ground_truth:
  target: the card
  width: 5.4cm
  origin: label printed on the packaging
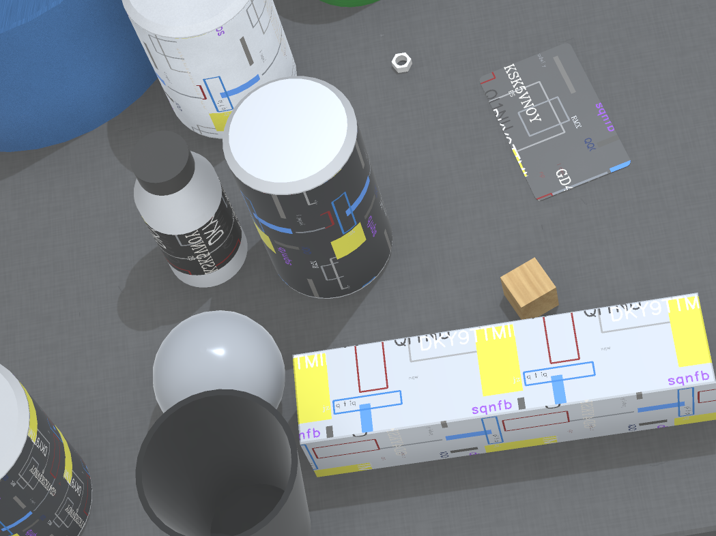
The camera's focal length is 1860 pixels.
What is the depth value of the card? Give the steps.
Actual span = 5.4 cm (given)
Opposite edges: (509, 143), (598, 100)
Apparent span = √((598 − 509)² + (143 − 100)²) = 99 px
Depth = focal length × actual span / apparent span = 1860 × 5.4 / 99 = 101.5 cm
